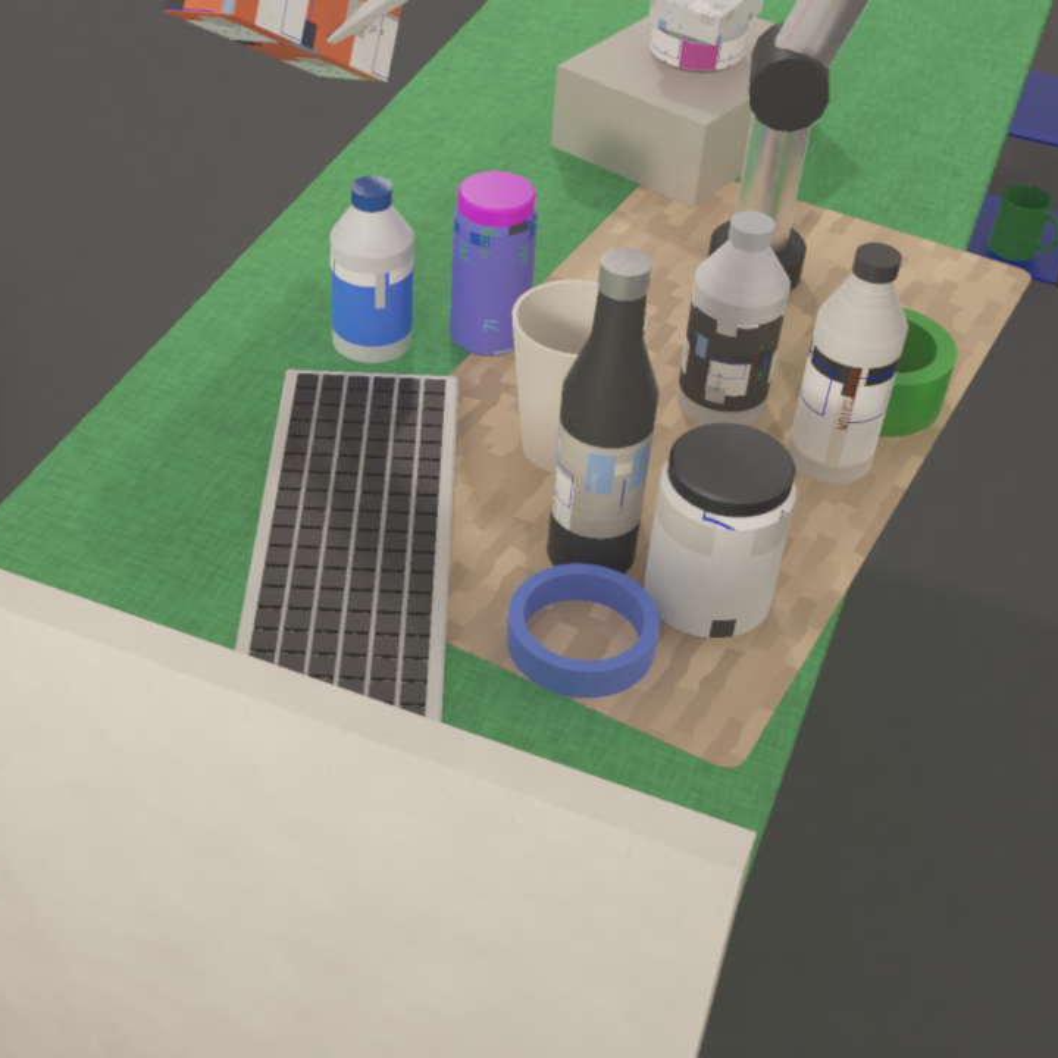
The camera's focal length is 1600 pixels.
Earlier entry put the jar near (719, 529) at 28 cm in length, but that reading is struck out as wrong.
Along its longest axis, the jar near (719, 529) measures 14 cm.
